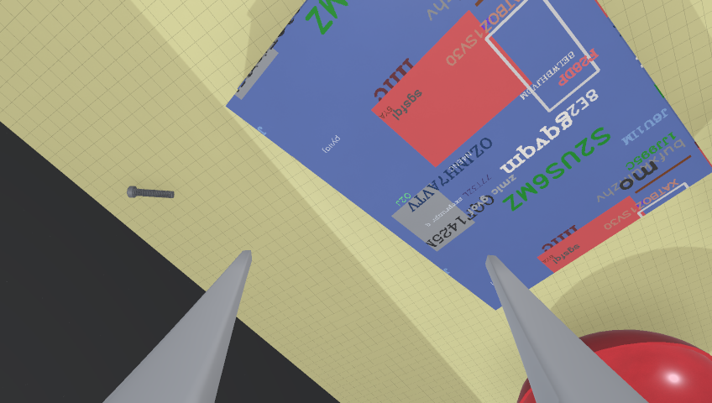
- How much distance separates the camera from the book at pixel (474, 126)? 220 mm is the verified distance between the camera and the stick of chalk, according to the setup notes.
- 227 mm
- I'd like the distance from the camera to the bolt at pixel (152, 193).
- 274 mm
